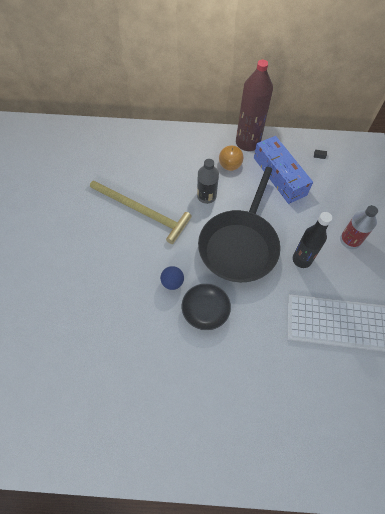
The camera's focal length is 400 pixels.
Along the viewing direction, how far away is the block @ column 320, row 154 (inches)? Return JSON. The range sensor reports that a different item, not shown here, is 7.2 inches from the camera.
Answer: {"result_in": 53.5}
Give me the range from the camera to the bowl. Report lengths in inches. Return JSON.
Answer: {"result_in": 44.1}
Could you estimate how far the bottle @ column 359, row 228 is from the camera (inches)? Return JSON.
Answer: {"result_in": 44}
